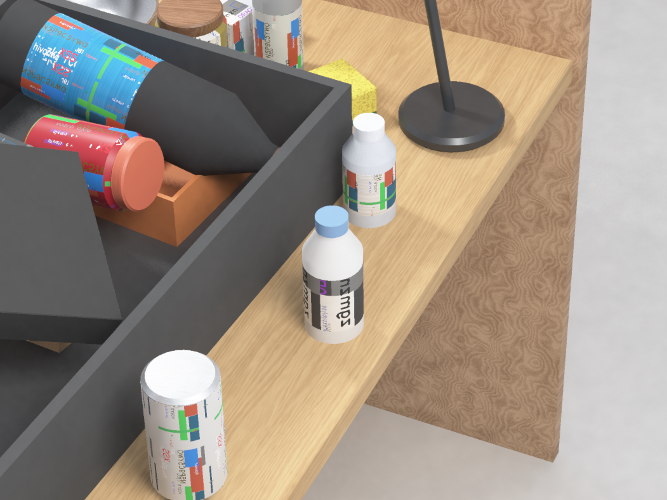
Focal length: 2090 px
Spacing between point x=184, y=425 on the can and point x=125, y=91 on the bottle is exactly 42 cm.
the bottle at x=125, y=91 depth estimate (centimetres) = 199
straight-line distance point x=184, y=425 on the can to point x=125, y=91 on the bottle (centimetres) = 42
